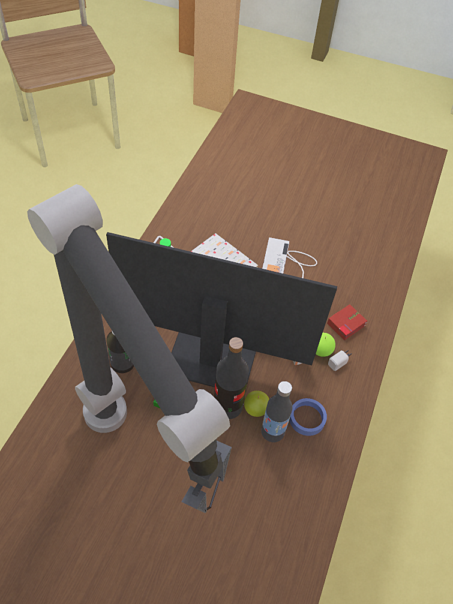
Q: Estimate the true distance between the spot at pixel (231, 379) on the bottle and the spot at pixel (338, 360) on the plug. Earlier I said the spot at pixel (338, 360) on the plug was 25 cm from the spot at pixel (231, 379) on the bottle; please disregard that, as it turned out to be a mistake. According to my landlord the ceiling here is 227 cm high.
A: 37 cm
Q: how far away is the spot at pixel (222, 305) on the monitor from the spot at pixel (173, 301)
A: 14 cm
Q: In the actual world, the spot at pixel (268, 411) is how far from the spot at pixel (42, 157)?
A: 213 cm
